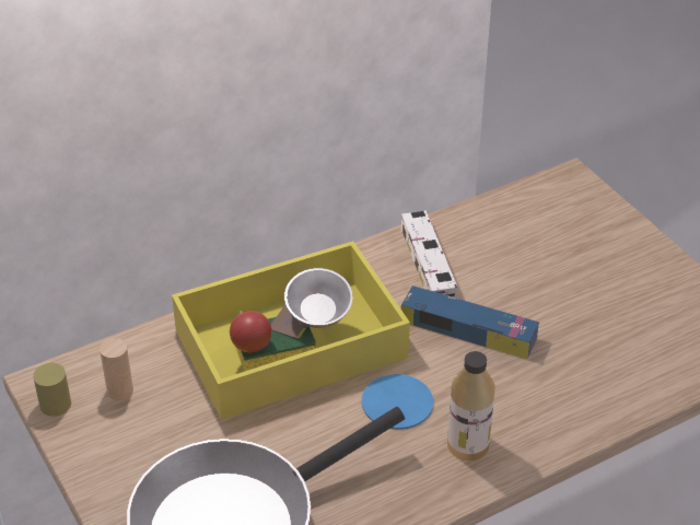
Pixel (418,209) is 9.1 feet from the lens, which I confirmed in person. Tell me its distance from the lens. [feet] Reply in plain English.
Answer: It's 9.1 feet.
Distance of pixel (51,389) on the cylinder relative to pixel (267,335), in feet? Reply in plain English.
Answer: Straight line: 1 foot.
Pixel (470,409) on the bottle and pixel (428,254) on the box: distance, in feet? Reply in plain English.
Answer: Straight line: 1.3 feet.
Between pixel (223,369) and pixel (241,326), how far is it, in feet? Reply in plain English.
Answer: 0.3 feet
